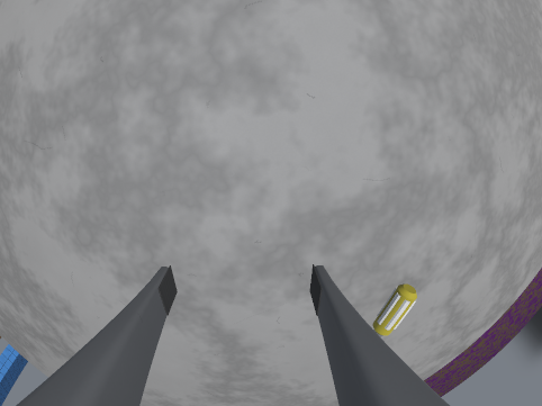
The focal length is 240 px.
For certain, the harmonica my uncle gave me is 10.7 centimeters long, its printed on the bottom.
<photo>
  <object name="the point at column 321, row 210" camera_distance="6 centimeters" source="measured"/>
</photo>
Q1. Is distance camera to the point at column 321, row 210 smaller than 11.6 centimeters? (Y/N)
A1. Y.

